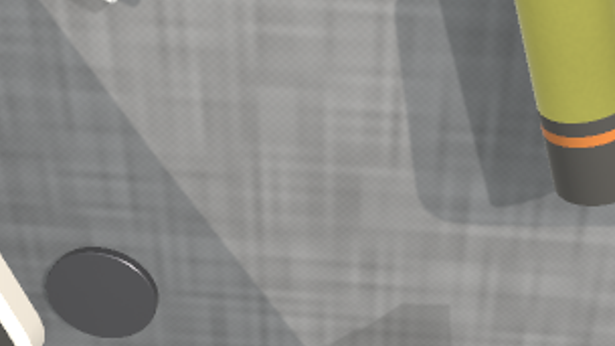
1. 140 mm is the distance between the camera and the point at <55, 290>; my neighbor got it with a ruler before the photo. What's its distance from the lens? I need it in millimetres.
140 mm, going by the figure you gave.
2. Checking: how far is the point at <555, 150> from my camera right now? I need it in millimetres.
The depth is 104 mm.
